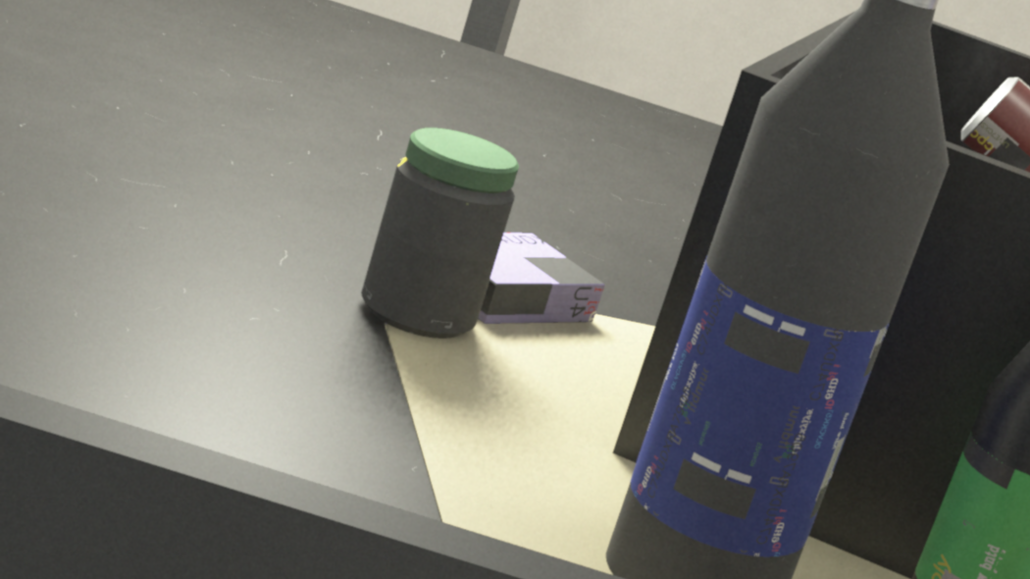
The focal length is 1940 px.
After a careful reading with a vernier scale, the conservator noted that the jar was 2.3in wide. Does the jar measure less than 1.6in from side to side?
no
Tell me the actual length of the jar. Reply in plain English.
It's 4in long.
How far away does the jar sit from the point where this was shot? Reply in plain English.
The depth is 36.9in.
